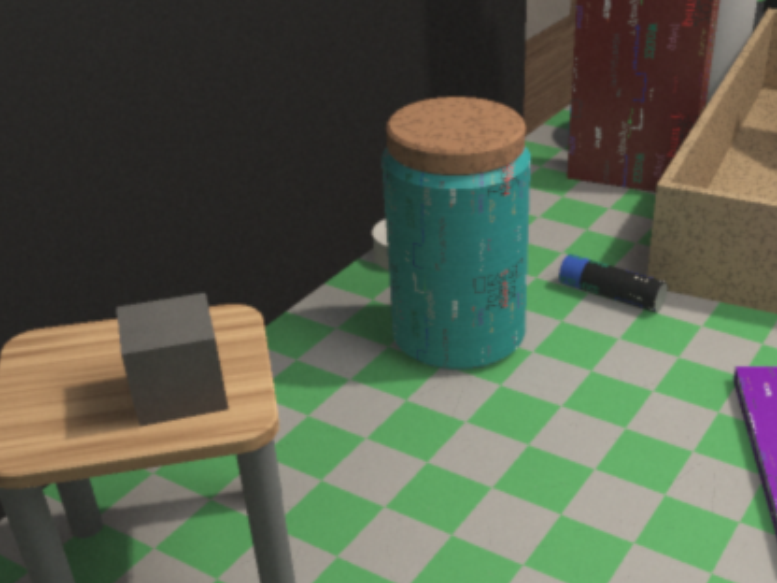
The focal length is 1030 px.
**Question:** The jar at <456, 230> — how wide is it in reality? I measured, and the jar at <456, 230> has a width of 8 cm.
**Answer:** 8 cm

